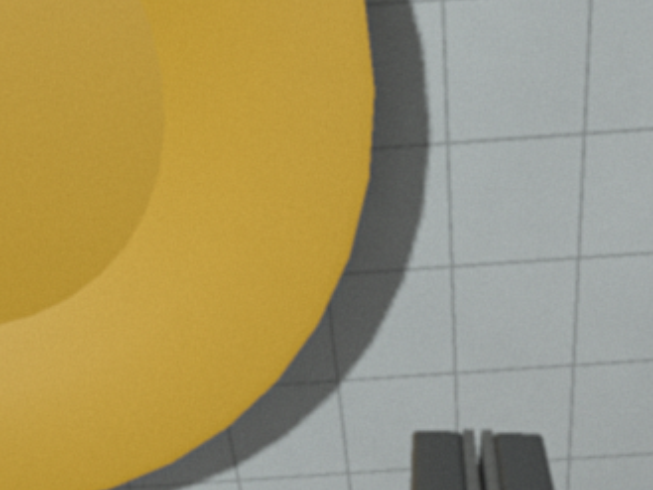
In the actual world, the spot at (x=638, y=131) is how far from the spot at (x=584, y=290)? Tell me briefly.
Somewhere around 0.044 m.
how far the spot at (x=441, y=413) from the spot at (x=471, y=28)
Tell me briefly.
It comes to 0.107 m.
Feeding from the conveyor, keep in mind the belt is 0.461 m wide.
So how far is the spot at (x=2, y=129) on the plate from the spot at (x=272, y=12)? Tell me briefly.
I'd say 0.072 m.
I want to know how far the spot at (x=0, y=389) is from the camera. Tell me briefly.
It's 0.232 m away.
